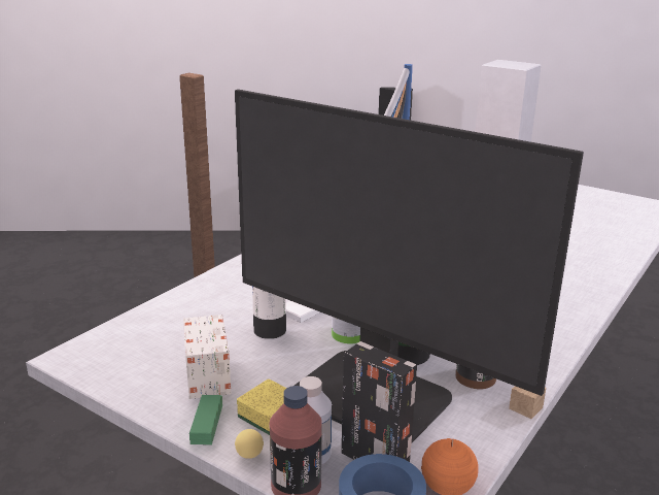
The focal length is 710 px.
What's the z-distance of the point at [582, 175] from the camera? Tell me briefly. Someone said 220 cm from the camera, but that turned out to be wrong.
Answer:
362.9 cm.
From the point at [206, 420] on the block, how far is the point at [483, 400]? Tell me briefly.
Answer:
Roughly 43.3 cm in a straight line.
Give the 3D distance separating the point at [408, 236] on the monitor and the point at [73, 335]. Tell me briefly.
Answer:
Around 207.7 cm.
